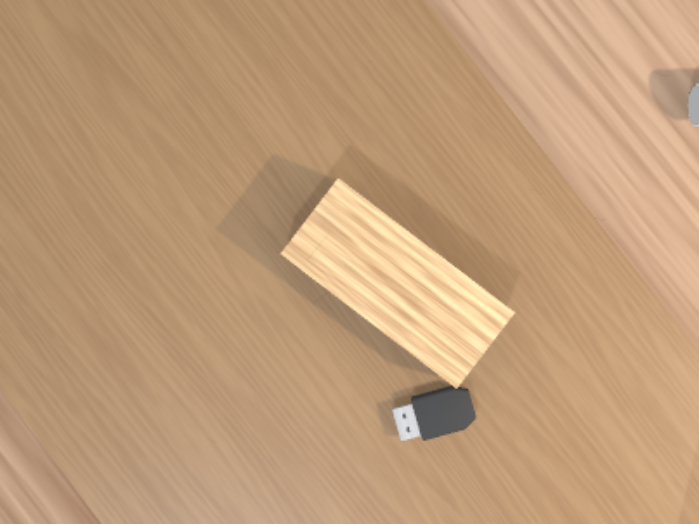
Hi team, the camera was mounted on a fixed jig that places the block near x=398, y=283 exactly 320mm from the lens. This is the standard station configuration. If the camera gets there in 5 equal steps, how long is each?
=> That would be 64mm.
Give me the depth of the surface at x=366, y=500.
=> 341mm from the camera.
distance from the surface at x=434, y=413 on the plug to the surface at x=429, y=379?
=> I get 13mm.
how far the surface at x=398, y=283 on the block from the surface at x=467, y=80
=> It comes to 82mm.
